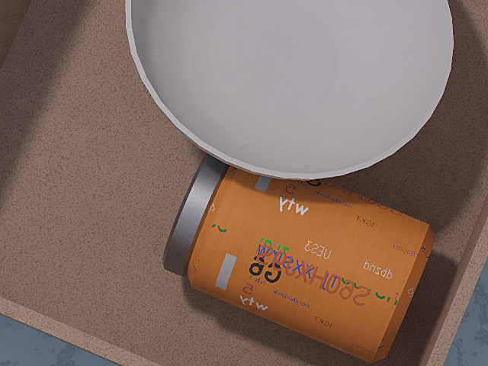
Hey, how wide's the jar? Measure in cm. 8 cm
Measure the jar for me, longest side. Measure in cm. 13.1 cm
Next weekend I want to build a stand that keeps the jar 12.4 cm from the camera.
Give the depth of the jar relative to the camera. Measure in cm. 102 cm
